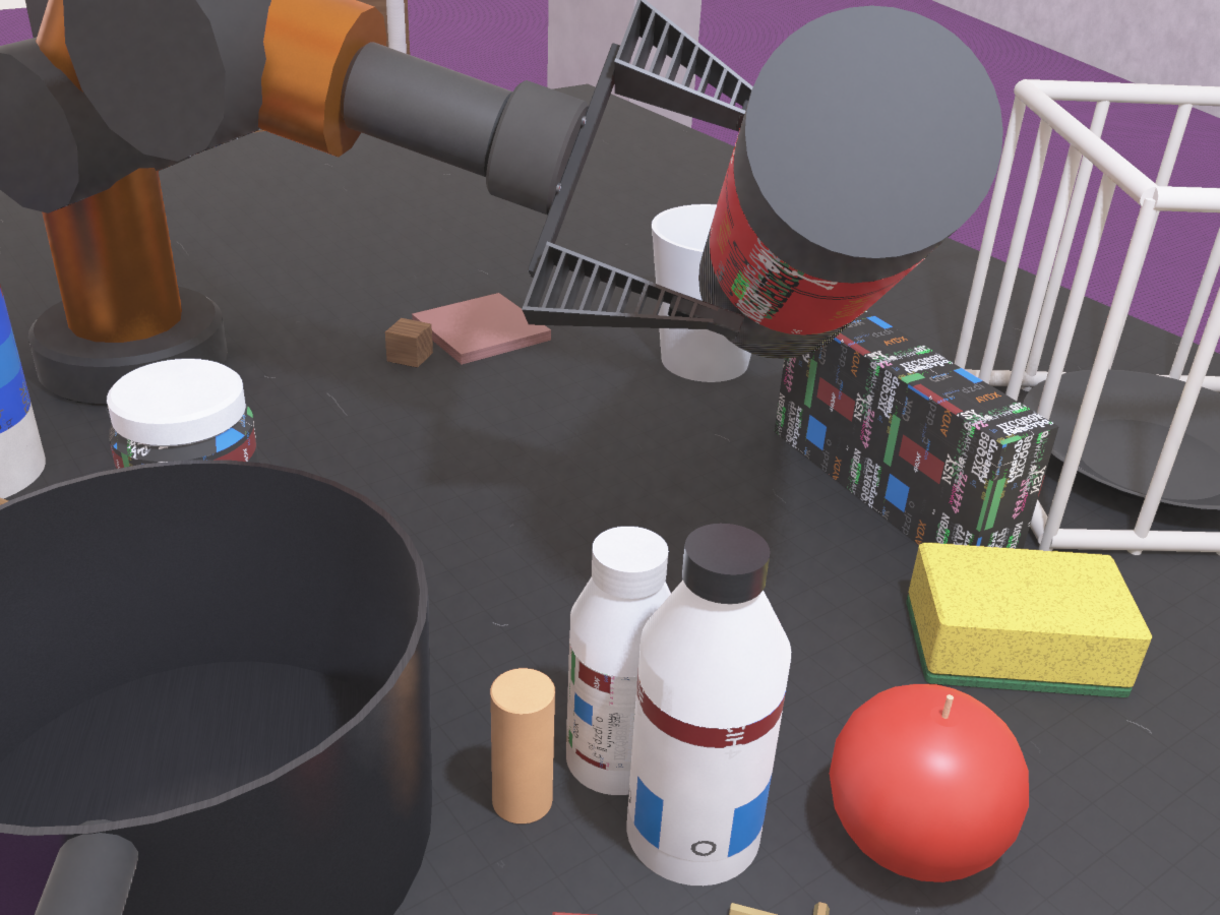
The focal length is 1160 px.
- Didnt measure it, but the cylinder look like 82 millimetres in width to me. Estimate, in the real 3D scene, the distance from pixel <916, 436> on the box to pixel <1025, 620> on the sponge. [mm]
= 133
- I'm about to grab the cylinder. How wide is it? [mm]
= 25
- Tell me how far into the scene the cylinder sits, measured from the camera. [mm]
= 462
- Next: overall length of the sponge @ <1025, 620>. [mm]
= 111
